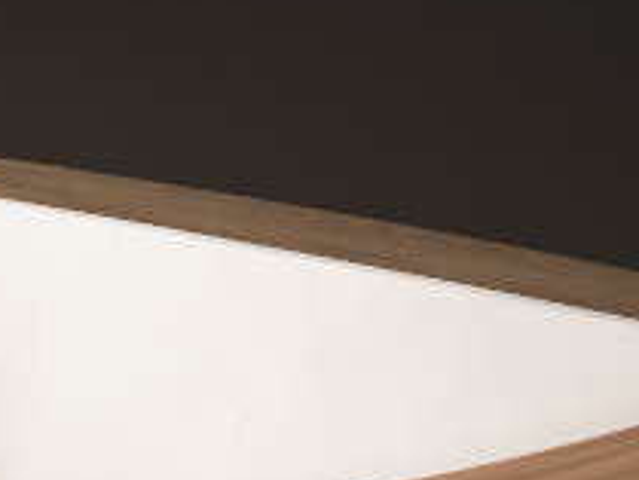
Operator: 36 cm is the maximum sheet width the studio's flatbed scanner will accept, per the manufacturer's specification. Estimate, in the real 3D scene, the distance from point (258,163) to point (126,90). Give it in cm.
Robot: Estimated: 16.3 cm.
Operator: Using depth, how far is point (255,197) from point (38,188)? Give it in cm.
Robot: The distance is about 27.3 cm.
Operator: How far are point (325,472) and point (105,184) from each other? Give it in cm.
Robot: 81.4 cm or so.
